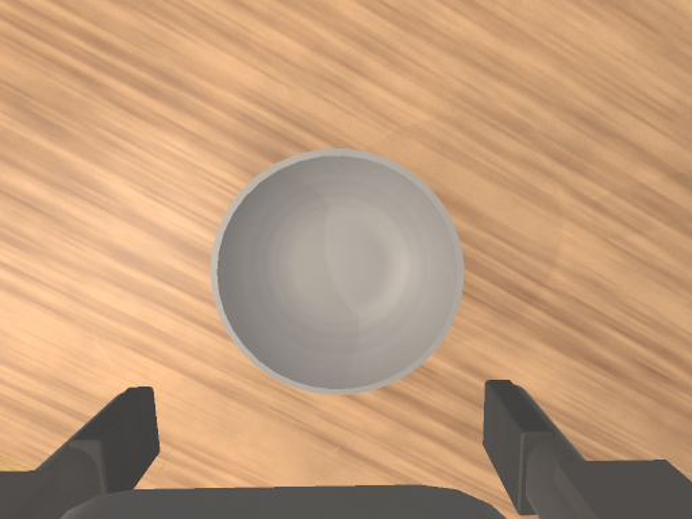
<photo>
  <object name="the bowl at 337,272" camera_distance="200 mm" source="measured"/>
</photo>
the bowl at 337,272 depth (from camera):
200 mm.
